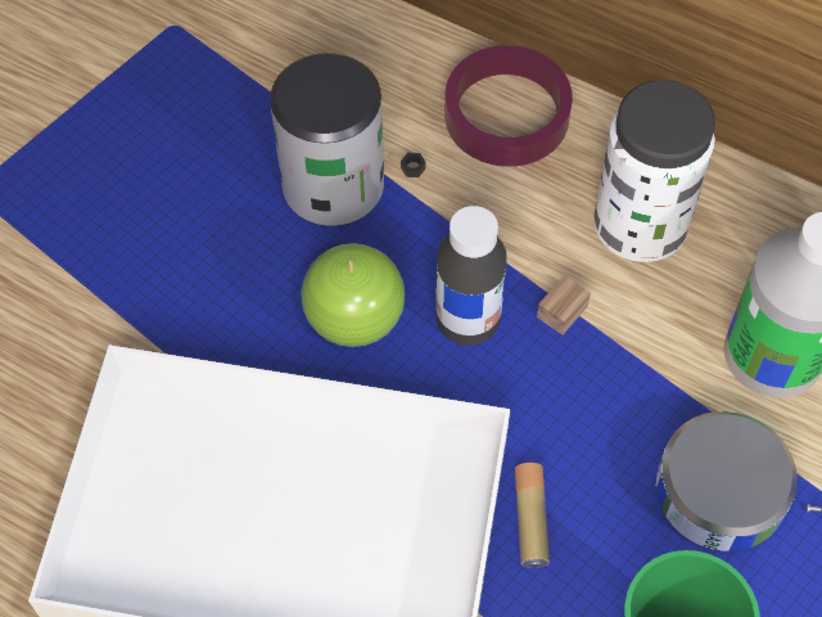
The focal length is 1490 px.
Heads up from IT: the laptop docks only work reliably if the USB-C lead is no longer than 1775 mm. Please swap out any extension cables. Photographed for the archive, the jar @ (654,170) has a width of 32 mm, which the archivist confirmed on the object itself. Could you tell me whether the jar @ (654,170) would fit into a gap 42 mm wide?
yes

